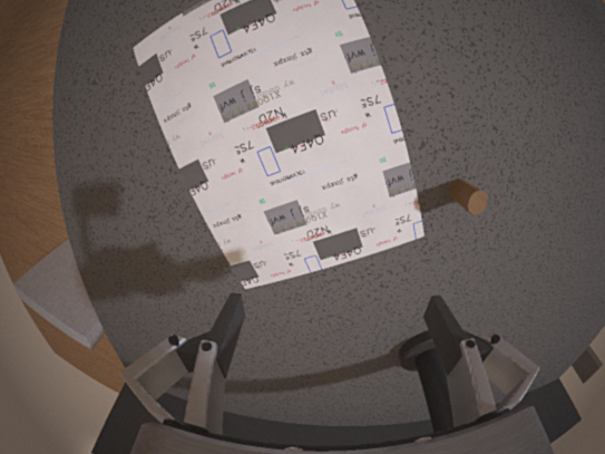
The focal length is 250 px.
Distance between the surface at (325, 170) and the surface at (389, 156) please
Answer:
5.9 cm.
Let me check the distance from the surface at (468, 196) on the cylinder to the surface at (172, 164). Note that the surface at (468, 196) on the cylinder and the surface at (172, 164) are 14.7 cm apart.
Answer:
14.7 cm.
